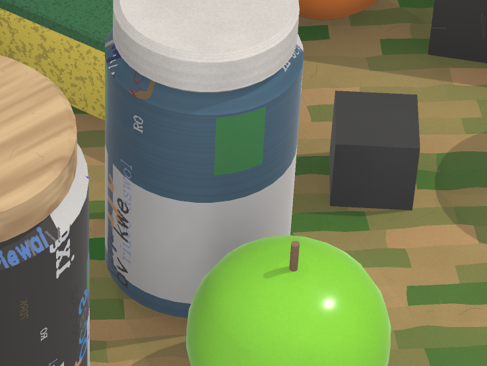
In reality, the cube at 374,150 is 3cm wide.
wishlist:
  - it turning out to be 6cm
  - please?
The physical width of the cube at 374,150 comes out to 3cm.
